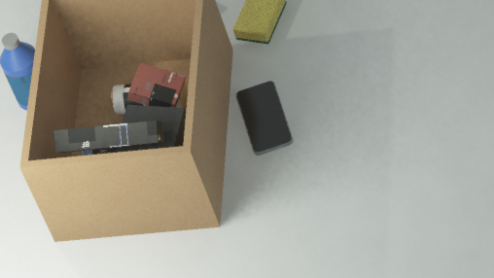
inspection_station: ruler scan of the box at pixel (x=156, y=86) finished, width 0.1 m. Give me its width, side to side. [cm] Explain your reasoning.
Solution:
Physical span ≈ 10.0 cm (from the question)
So the width is 10.0 cm.
